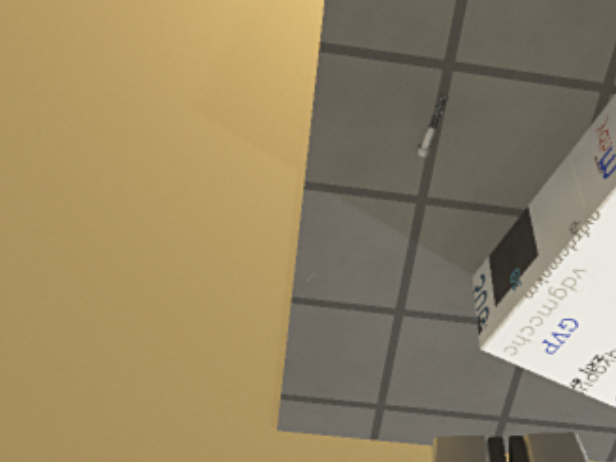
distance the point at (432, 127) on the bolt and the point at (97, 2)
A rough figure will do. 0.12 m.
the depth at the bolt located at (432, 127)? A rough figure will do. 0.31 m.
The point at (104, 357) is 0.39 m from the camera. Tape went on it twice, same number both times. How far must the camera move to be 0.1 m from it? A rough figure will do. 0.29 m.
